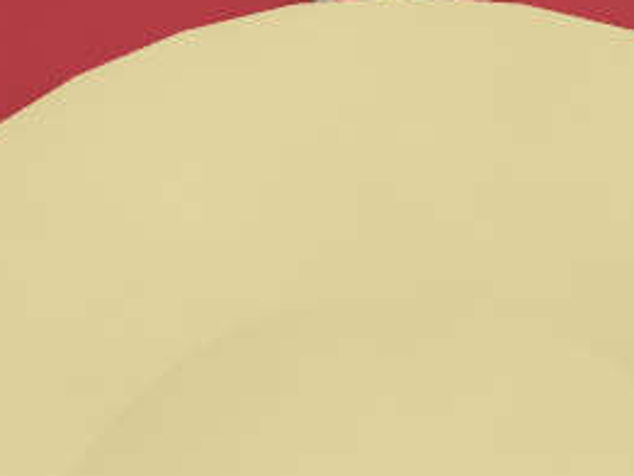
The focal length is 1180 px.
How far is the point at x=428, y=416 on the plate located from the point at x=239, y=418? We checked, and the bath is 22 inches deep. 1.2 inches.
